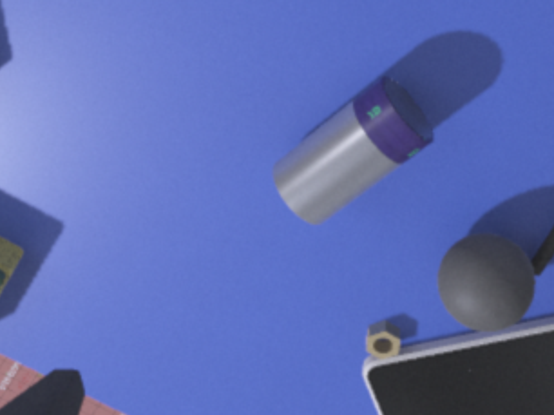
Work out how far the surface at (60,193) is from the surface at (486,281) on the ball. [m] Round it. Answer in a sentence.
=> That's roughly 0.2 meters.
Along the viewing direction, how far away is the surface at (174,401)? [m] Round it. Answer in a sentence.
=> It's about 0.42 meters away.
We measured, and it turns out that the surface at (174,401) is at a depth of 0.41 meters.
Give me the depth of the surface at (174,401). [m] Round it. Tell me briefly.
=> From what you told me, 0.41 meters.
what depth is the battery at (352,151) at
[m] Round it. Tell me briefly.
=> 0.28 meters from the camera.
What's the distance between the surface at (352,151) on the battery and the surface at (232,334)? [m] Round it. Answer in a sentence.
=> I get 0.14 meters.
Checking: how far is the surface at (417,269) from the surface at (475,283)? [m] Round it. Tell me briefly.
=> Straight line: 0.05 meters.
